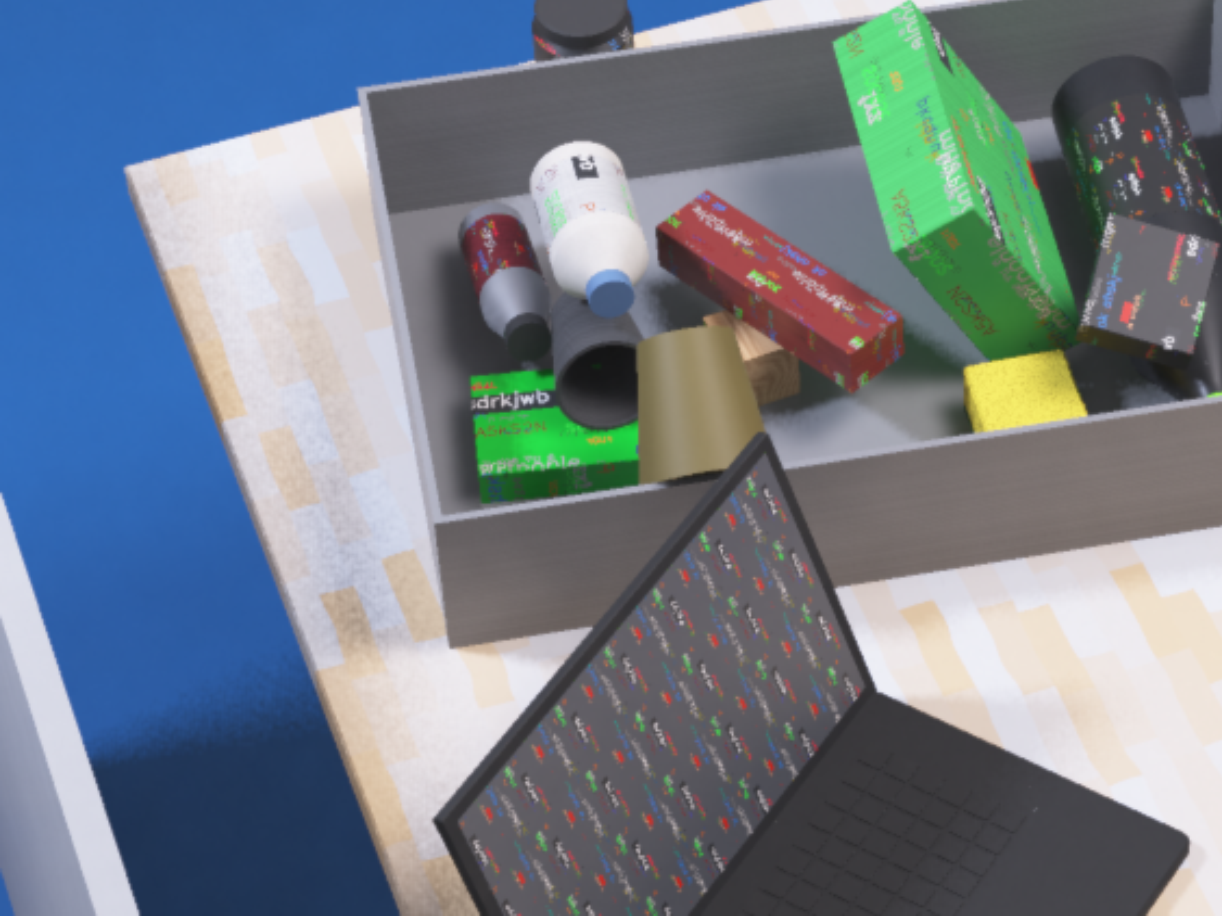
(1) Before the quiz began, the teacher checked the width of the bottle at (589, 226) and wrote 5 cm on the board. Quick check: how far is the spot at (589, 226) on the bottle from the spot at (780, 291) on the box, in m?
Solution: 0.11 m
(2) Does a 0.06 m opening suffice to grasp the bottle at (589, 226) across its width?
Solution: Yes
